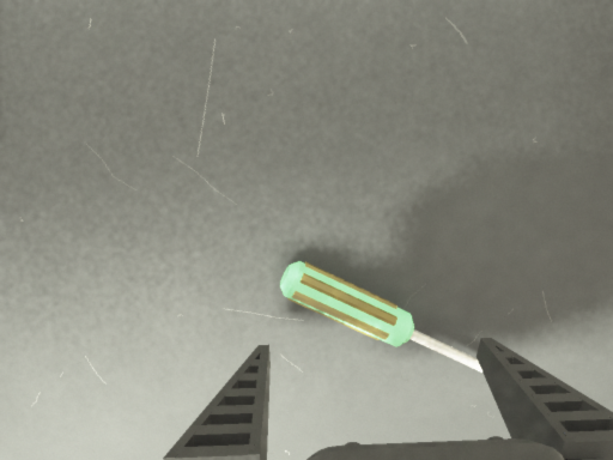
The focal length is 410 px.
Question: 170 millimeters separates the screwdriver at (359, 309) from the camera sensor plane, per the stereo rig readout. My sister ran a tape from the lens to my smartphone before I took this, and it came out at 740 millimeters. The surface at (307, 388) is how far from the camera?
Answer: 201 millimeters

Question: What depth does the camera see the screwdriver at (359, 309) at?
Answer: 170 millimeters

